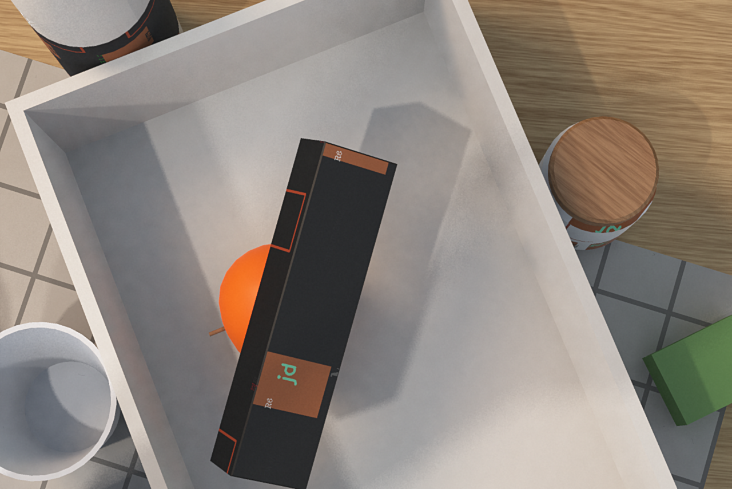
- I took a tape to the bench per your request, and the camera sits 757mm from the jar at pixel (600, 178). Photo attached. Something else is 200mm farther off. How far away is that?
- 957mm.
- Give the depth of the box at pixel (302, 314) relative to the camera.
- 734mm.
